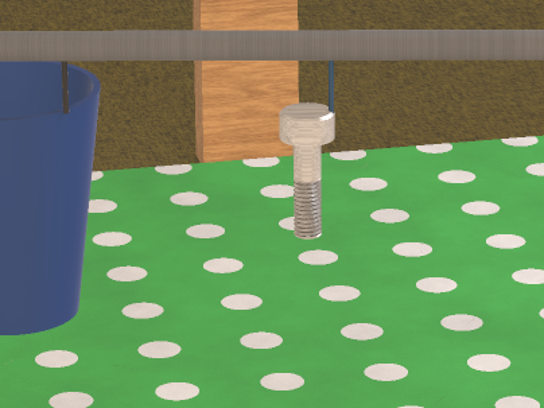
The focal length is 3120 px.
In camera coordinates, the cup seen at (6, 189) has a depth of 1.3 meters.
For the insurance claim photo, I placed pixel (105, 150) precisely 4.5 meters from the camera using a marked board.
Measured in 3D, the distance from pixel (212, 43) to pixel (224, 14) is 3.1 meters.
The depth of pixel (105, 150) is 4.5 meters.
